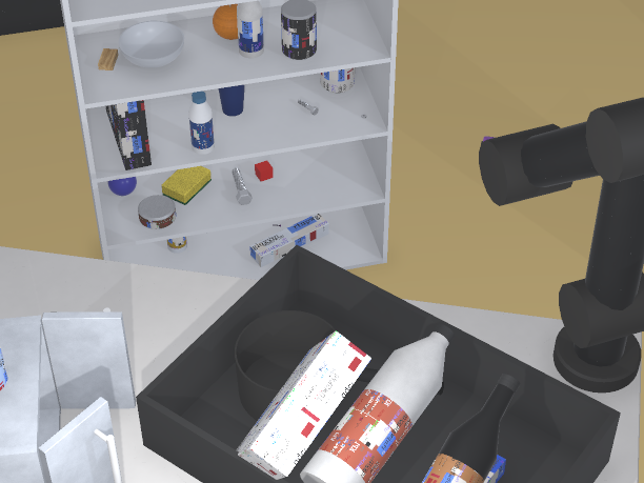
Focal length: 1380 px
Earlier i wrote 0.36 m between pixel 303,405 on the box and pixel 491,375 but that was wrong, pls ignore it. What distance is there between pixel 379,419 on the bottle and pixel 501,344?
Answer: about 0.41 m
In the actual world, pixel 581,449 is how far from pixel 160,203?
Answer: about 1.34 m
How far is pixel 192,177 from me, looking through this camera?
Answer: about 3.2 m
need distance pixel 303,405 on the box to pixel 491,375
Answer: about 0.38 m
